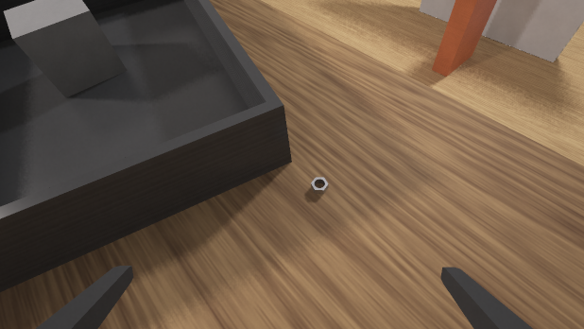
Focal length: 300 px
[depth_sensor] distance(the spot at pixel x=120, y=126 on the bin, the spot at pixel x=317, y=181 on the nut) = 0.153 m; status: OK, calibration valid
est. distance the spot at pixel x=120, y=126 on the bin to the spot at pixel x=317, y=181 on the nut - 0.153 m
